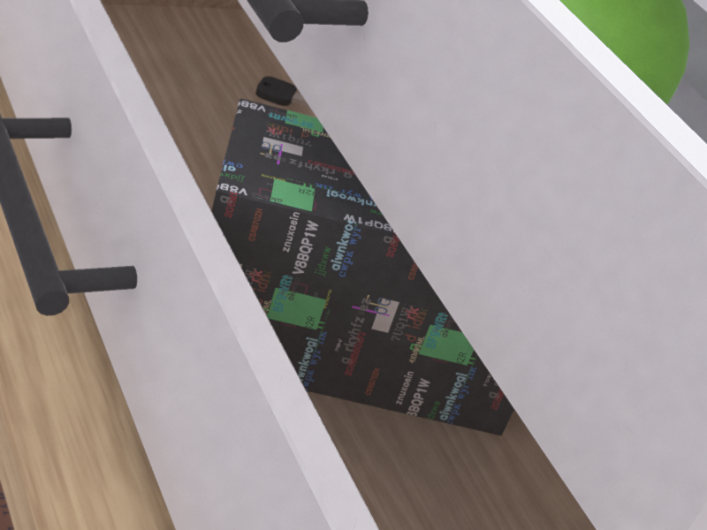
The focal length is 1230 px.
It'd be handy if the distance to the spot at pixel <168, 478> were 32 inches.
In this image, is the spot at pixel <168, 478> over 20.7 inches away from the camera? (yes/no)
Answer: No.
